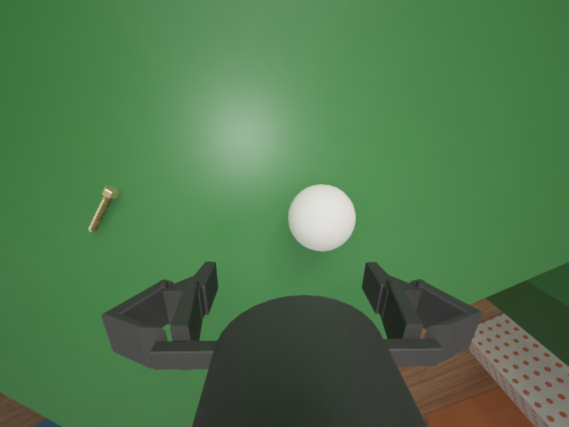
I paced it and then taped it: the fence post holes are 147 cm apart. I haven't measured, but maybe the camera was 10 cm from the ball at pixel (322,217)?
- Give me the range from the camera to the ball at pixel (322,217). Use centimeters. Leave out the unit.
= 12.7
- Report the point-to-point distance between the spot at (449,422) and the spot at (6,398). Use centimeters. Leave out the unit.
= 318.5
